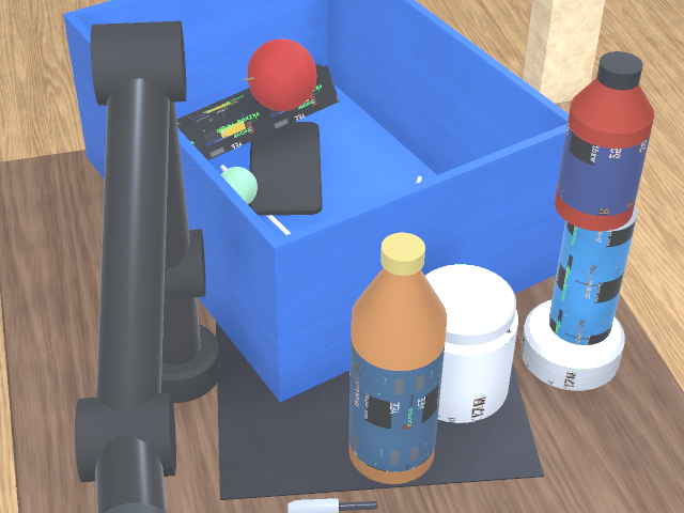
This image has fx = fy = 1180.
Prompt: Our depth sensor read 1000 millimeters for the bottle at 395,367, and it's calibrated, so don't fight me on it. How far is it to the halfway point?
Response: 500 millimeters

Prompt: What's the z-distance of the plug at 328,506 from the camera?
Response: 1070 millimeters

